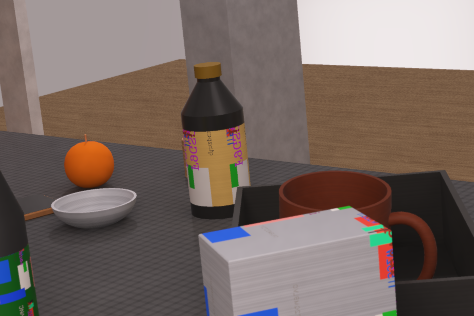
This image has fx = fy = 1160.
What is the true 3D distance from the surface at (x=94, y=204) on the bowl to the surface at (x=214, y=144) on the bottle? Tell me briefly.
approx 0.18 meters
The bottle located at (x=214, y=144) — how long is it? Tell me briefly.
Looks like 0.17 meters.
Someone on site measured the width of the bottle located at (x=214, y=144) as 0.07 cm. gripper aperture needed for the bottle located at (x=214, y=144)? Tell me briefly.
Roughly 0.07 meters. The 0.07 cm figure must have the wrong number or unit.
